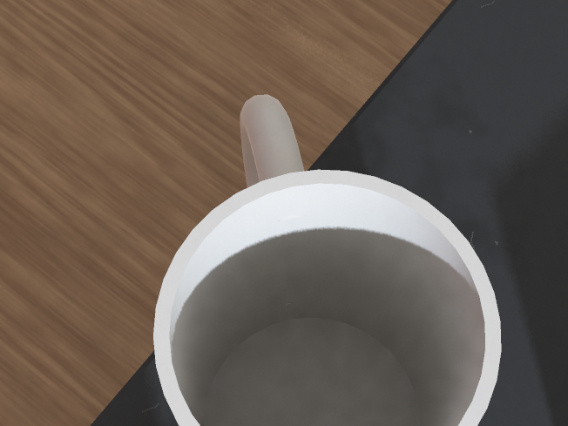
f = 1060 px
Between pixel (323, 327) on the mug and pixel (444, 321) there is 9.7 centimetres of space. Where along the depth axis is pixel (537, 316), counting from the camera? 42.5 centimetres
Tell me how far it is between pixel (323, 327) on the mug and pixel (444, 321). 9.7 centimetres
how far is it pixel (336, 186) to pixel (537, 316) 16.5 centimetres
